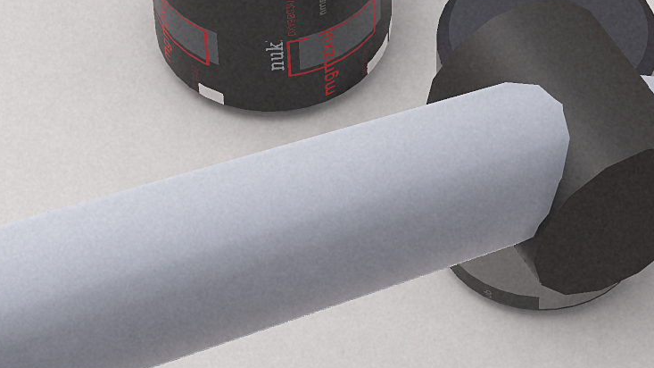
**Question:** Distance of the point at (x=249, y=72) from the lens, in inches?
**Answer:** 48.3

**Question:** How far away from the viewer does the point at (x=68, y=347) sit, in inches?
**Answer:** 32

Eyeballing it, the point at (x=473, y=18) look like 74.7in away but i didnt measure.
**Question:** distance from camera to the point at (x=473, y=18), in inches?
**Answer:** 44.5

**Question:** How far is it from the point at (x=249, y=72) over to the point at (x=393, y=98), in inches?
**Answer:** 2.3

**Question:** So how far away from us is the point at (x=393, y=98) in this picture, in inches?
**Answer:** 49.3

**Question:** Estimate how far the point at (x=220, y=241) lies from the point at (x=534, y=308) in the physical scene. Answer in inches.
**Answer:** 13.7

